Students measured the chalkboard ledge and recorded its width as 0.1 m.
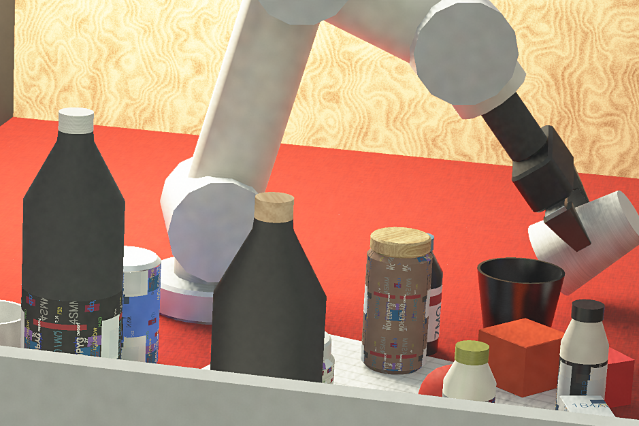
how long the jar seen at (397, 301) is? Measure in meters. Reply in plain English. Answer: Around 0.14 m long.
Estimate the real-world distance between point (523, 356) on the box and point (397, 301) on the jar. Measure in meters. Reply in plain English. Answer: They're about 0.13 m apart.
